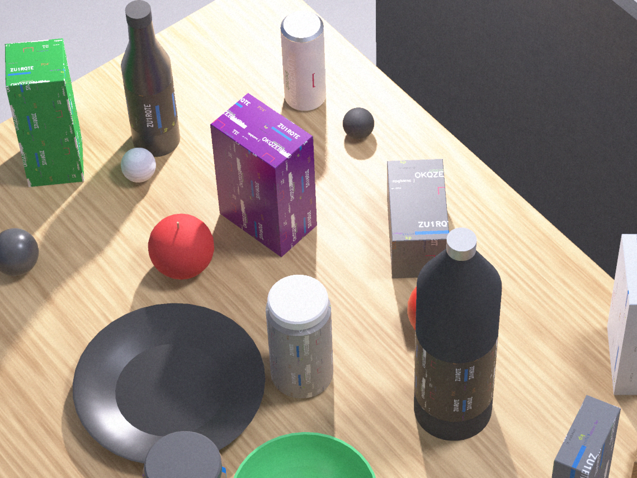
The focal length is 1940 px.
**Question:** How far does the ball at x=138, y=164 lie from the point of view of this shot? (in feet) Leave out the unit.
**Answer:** 7.7

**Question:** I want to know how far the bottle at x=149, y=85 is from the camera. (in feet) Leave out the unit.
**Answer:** 7.6

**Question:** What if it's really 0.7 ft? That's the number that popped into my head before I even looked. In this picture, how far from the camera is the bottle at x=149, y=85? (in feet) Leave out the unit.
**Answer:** 7.6

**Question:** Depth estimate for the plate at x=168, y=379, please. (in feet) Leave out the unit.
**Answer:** 7.2

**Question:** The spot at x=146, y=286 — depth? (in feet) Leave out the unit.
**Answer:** 7.5

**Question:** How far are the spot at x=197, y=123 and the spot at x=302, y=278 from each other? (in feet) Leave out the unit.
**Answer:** 1.3

